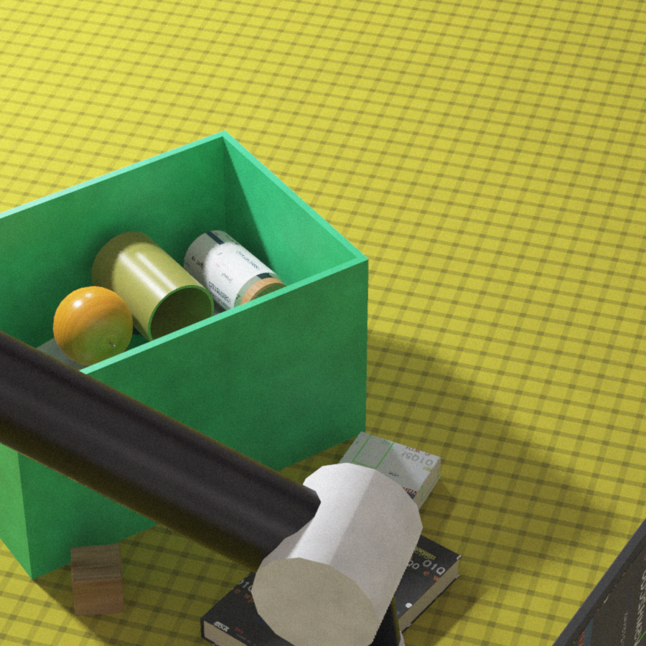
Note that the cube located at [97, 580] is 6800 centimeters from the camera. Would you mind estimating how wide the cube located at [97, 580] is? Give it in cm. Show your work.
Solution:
6800 centimeters can't be right, so I'll go by the picture.
Depth ≈ 204.9 cm
Opposite edges: (71, 581), (122, 578)
Size in pixels = √((122 − 71)² + (581 − 578)²) = 51 px
Focal length ≈ 2240 px
Actual size = depth × size in pixels ÷ focal length = 204.9 × 51 ÷ 2240 = 4.7 cm
